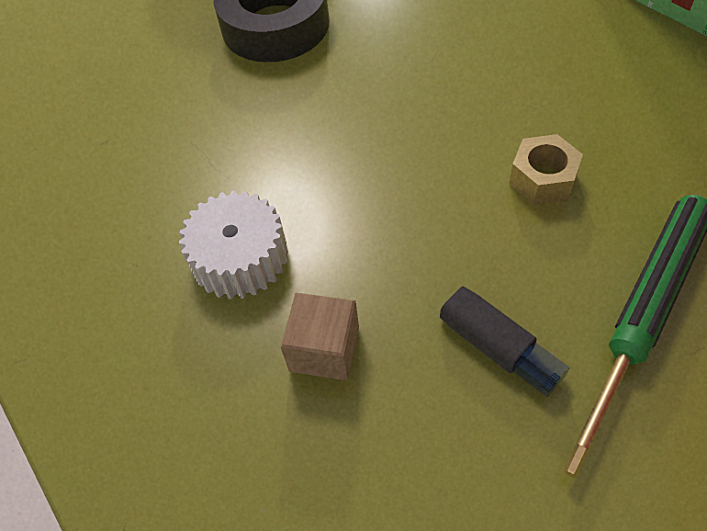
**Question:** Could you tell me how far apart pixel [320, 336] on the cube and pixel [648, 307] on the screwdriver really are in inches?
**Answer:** ~4.6 in.

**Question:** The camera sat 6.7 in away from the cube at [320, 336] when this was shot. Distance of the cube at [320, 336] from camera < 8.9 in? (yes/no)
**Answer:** Yes.

